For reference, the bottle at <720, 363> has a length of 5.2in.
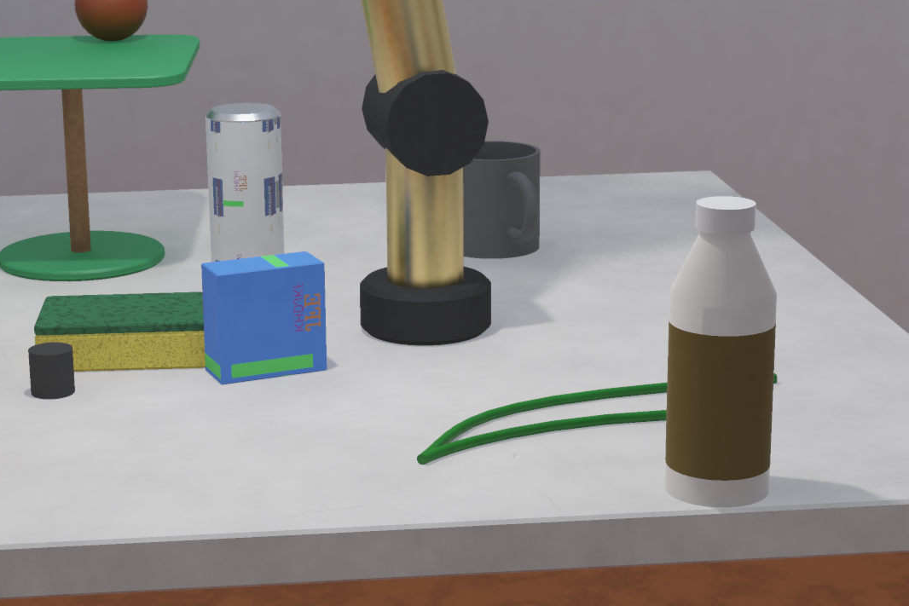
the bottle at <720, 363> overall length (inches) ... 5.2
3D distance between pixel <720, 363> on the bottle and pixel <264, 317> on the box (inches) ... 10.8
